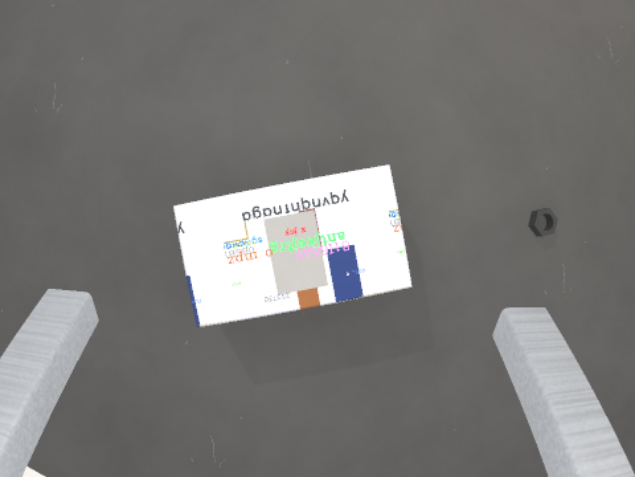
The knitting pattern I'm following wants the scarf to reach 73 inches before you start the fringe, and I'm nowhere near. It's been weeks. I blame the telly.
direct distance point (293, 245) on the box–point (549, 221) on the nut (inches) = 6.5
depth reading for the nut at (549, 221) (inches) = 9.8
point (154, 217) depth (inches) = 9.5
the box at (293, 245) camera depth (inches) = 8.1
